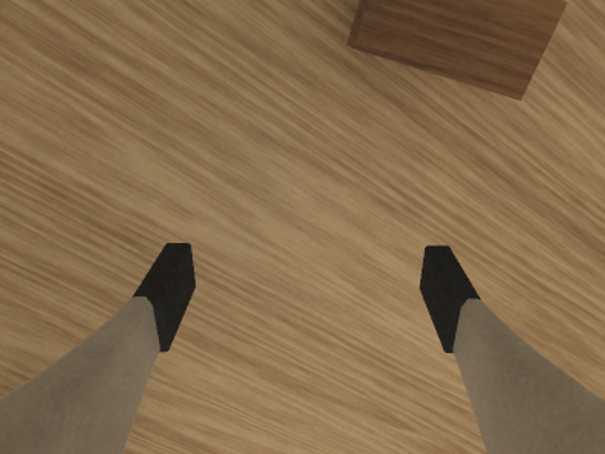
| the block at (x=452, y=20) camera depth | 16.6 cm |
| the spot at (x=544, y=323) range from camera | 27.3 cm |
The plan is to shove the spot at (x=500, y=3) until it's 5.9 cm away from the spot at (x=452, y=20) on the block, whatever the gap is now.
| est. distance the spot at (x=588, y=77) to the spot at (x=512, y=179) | 6.1 cm |
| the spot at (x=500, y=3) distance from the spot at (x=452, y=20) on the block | 2 cm |
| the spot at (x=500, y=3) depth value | 16.3 cm |
